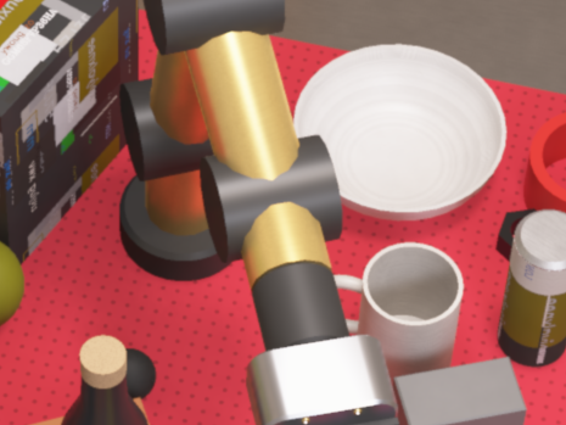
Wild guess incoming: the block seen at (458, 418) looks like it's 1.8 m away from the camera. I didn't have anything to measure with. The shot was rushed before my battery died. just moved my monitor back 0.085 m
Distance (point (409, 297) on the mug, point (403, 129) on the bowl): 0.2 m.
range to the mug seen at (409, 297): 2.1 m.
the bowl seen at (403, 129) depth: 2.3 m.
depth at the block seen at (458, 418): 2 m.
